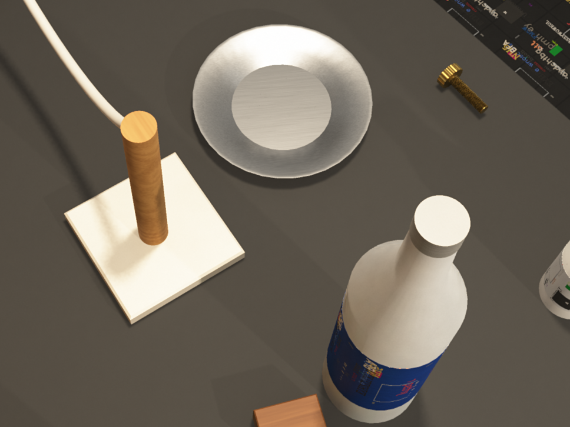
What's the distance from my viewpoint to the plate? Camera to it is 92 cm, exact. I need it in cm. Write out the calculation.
Distance from the camera ~ 92.0 cm (your figure)
So the depth is 92.0 cm.
